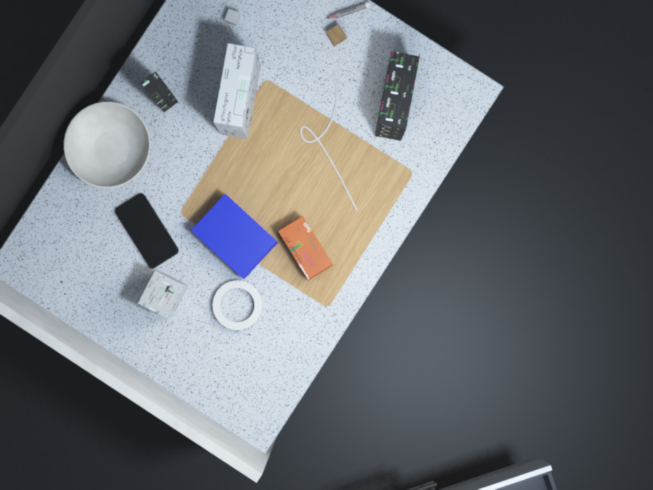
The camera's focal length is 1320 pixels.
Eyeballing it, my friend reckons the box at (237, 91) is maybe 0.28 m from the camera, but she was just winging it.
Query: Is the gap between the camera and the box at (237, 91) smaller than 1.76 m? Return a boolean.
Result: False
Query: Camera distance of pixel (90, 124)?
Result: Pixel (90, 124) is at a depth of 2.93 m.
